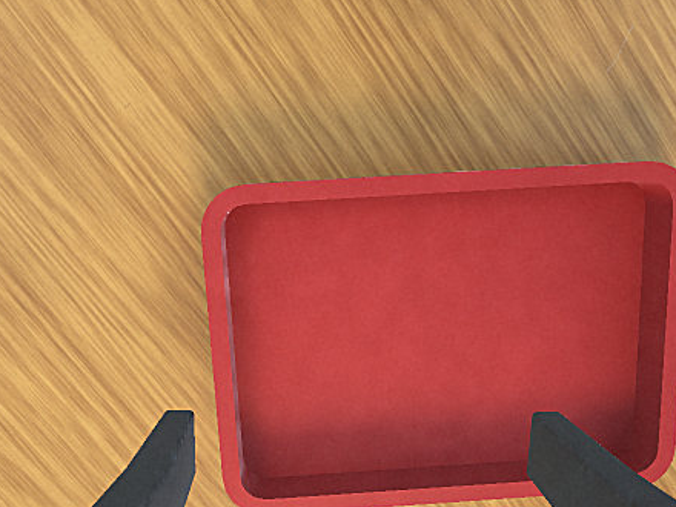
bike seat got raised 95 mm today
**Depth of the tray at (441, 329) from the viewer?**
about 238 mm

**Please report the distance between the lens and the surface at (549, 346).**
about 244 mm

